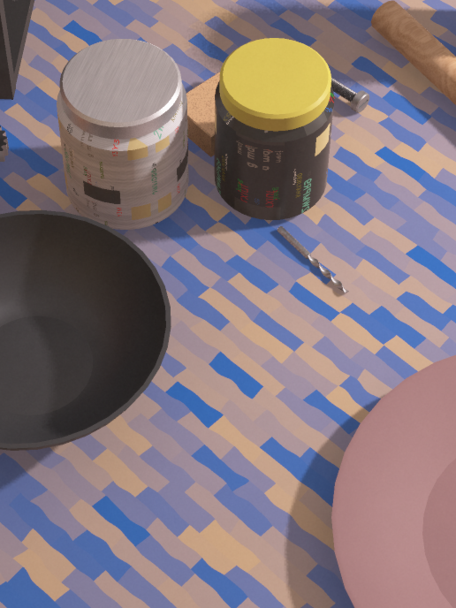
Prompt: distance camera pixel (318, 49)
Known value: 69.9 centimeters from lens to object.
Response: 69.9 centimeters

